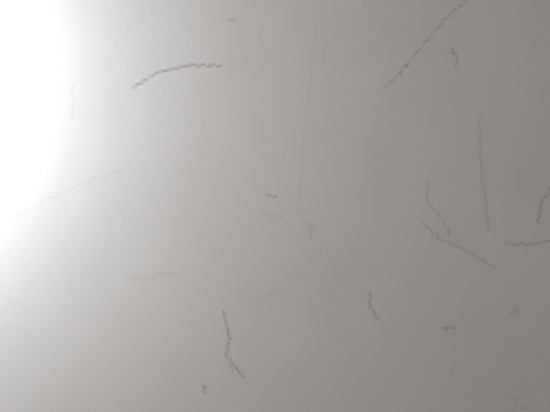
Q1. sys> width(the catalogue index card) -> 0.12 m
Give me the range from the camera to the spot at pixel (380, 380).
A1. 0.276 m

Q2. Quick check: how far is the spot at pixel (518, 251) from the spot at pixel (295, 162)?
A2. 0.059 m

